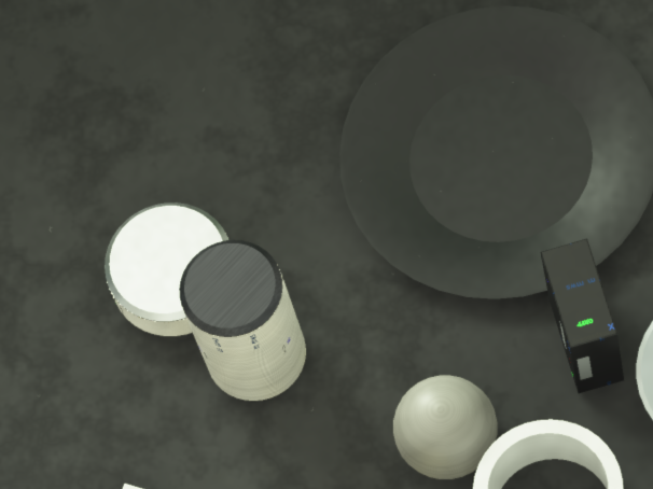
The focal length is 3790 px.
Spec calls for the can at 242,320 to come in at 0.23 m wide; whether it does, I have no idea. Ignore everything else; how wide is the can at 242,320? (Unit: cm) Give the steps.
Distance from the camera: about 238.8 cm
Edges: (196, 339), (290, 300)
Size in the image = sqrt((290 - 196)^2 + (339 - 300)^2) = 102 px
Physical size = distance from the camera * size in the image / focal length = 238.8 * 102 / 3790 = 6.4 cm
